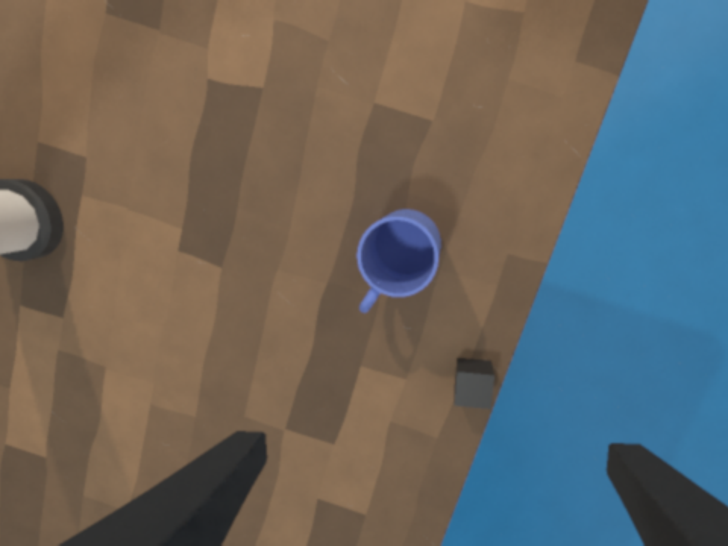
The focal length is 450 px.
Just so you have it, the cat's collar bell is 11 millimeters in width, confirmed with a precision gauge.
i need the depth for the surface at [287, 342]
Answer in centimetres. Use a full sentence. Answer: The camera is separated from the surface at [287, 342] by 52.6 cm.
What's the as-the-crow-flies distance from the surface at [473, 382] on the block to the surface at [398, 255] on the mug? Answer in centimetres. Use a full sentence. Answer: The Euclidean distance from the surface at [473, 382] on the block to the surface at [398, 255] on the mug measures 15.3 cm.
